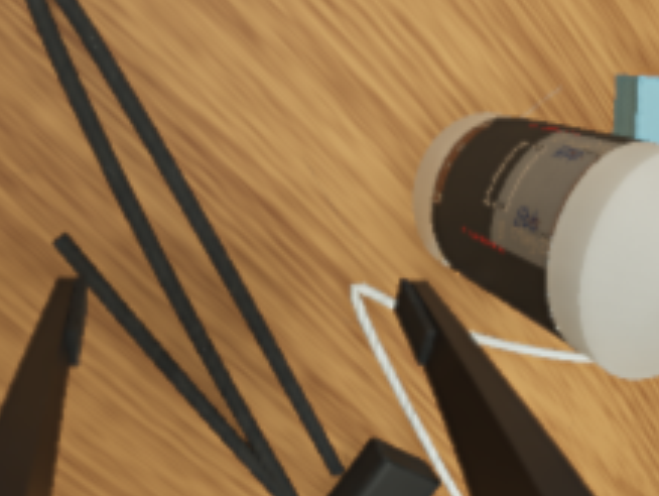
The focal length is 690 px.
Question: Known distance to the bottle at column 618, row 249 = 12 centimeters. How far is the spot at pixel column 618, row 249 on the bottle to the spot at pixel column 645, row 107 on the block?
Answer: In the real scene, the spot at pixel column 618, row 249 on the bottle and the spot at pixel column 645, row 107 on the block are separated by 10.1 centimeters, point to point.

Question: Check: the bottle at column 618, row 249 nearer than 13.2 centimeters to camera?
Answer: Yes.

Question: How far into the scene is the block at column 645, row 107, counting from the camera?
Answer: Measured from the camera, the block at column 645, row 107 is 19.9 centimeters away.

